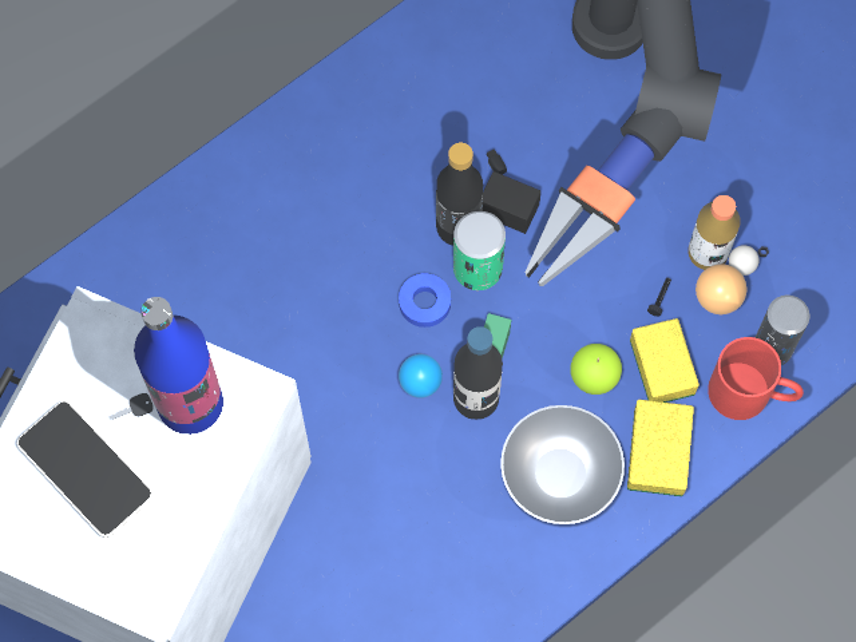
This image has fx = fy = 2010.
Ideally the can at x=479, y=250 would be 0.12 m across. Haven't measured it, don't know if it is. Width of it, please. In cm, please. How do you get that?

Distance from the camera ≈ 257.0 cm
Edges: (454, 250), (503, 250)
Span in the image = 503 − 454 = 49 px
Actual span = distance from the camera × span in the image / focal length = 257.0 × 49 / 2010 = 6.3 cm
